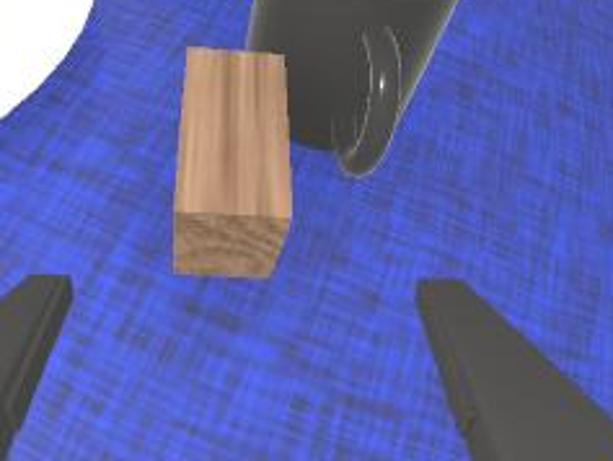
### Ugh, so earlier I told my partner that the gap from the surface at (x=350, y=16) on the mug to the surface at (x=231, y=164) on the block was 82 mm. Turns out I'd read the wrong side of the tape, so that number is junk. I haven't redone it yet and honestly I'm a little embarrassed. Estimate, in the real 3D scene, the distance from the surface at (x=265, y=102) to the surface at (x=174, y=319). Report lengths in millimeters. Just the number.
82

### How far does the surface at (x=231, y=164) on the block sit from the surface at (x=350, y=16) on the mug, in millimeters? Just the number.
63

